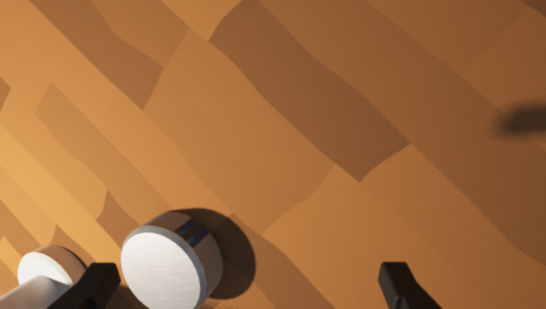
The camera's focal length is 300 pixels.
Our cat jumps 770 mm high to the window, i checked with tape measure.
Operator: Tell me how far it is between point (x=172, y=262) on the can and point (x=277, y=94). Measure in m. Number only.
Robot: 0.154
